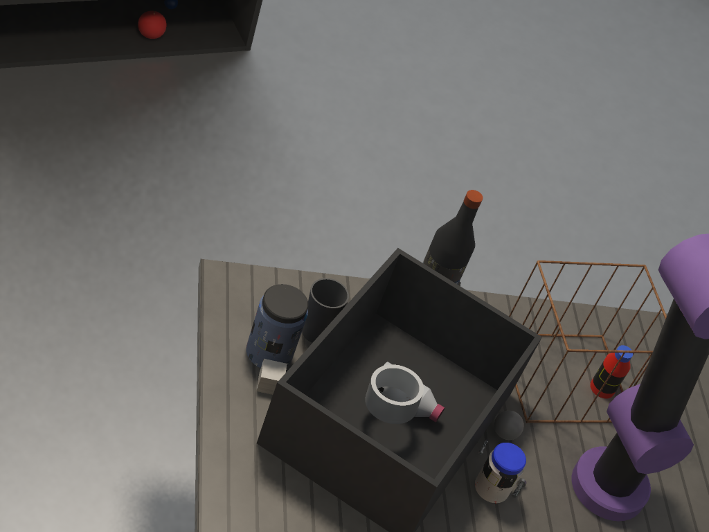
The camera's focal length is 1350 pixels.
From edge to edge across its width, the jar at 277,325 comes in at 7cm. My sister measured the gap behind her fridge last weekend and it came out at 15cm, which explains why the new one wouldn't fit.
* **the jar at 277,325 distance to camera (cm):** 195
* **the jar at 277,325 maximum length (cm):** 12
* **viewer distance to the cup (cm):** 202
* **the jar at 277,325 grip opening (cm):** 7
